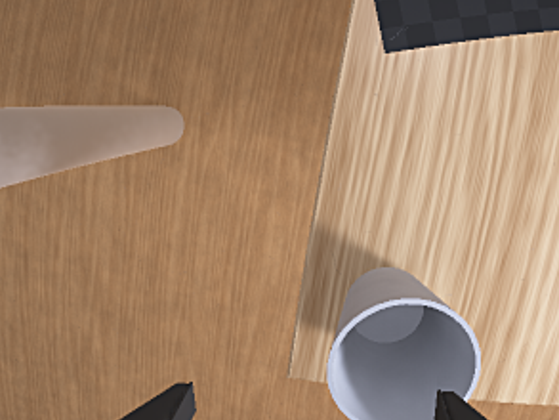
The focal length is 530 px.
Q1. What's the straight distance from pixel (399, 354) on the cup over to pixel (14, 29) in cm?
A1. 126 centimeters

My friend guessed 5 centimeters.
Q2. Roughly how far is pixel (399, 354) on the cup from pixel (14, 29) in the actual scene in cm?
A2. 126 centimeters

